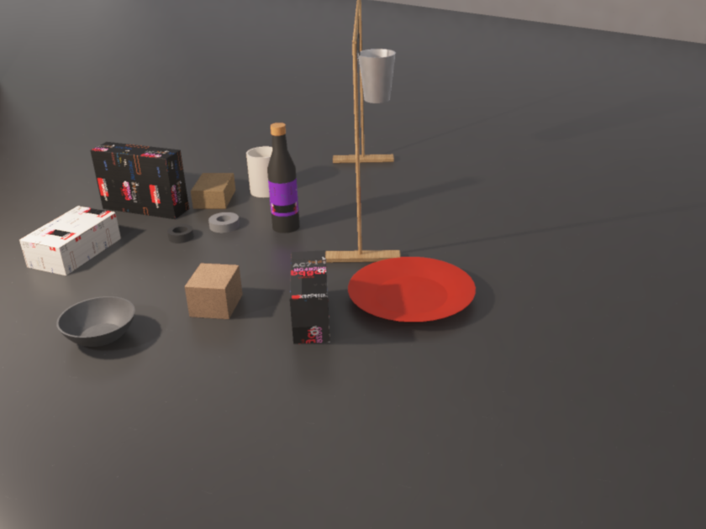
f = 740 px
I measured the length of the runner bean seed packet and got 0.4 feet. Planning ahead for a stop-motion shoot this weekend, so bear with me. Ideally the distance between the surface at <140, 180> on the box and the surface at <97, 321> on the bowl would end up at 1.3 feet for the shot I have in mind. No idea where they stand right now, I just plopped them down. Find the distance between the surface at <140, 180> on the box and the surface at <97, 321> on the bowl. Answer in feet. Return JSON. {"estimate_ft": 1.5}
